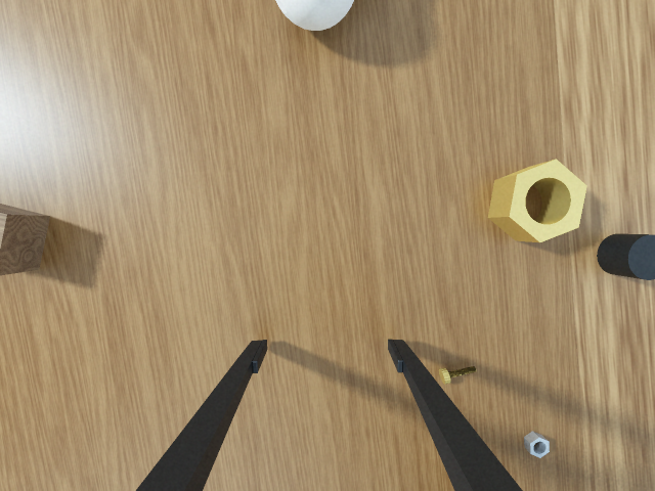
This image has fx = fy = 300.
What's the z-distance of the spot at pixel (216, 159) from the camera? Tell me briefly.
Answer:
Looks like 14.3 centimetres.
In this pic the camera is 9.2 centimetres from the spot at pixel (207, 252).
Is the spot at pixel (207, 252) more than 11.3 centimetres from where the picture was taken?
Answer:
nope
